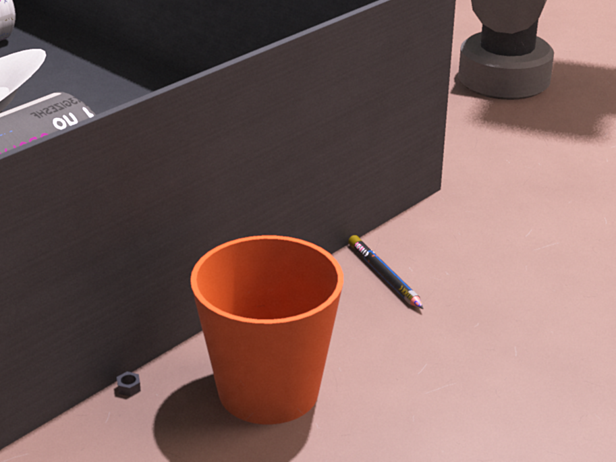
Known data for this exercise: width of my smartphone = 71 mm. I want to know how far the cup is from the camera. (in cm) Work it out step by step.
Physical size ≈ 7.3 cm
Endpoints: (198, 314), (329, 342)
Apparent size = √((329 - 198)² + (342 - 314)²) = 134 px
Focal length ≈ 1130 px
Distance = focal length · physical size / apparent size = 1130 · 7.3 / 134 = 61.6 cm
